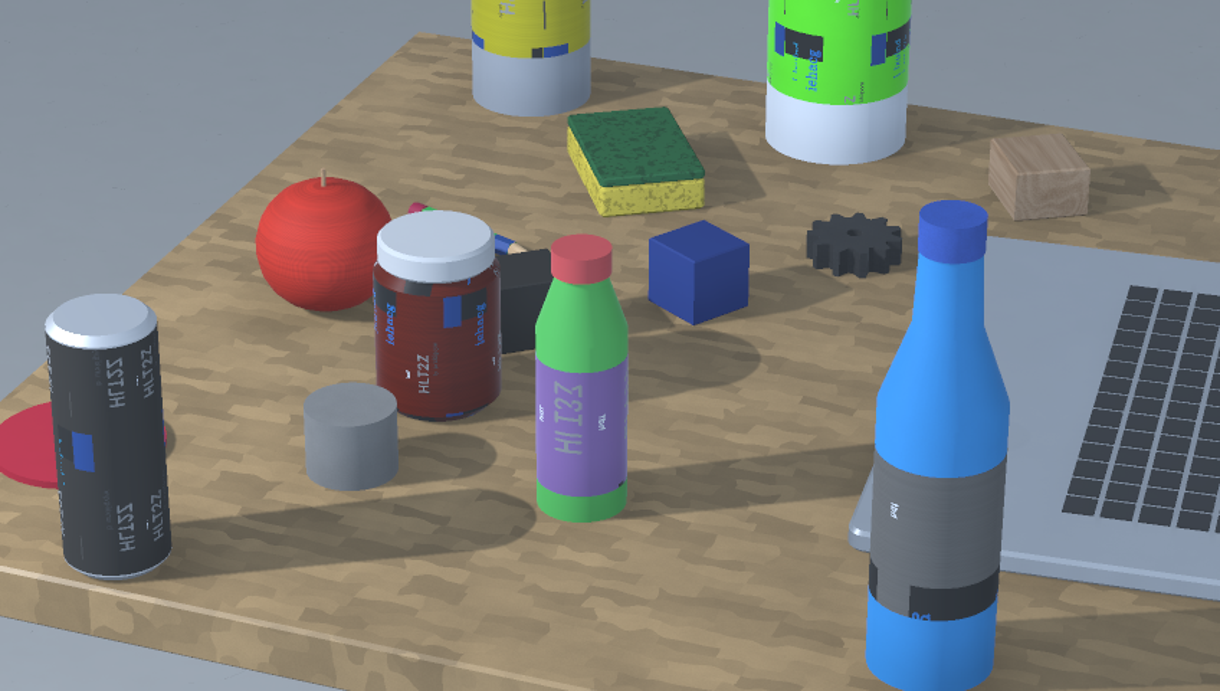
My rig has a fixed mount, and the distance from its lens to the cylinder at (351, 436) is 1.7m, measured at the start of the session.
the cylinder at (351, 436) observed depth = 1.7m
